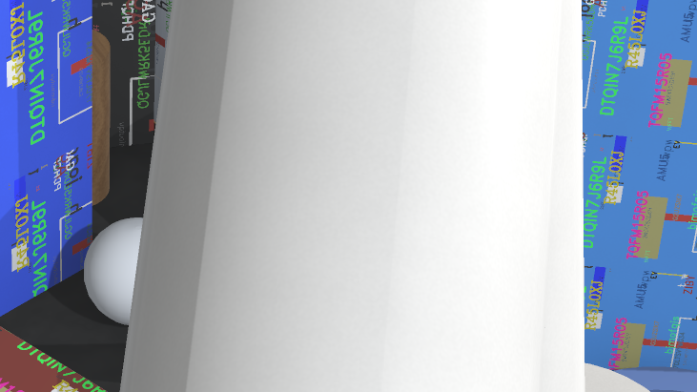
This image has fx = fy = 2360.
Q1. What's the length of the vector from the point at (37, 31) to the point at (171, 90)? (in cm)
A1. 46.4 centimetres

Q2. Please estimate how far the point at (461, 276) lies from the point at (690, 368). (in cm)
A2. 52.8 centimetres

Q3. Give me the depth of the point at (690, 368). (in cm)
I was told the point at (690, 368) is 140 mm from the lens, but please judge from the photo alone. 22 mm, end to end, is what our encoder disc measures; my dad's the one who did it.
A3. 90.3 centimetres

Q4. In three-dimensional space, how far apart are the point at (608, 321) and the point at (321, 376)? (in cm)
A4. 52.7 centimetres

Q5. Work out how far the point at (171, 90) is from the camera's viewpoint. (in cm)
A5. 42 centimetres

